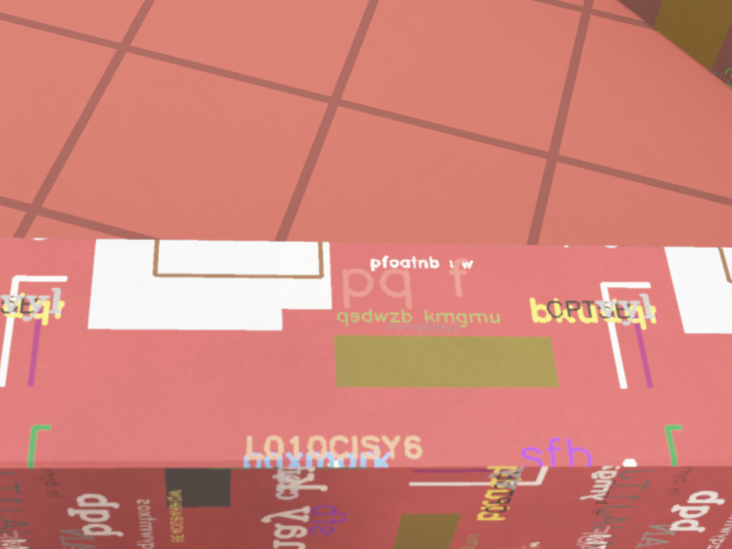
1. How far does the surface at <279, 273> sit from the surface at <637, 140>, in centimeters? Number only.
11.4
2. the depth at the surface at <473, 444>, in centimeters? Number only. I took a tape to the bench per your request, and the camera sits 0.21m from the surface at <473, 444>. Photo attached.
21
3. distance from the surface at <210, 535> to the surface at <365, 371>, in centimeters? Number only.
4.1
